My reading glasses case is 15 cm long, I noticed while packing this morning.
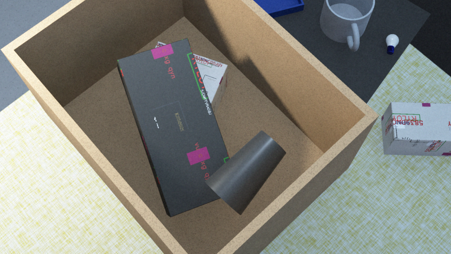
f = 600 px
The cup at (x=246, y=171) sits 81 cm from the camera.
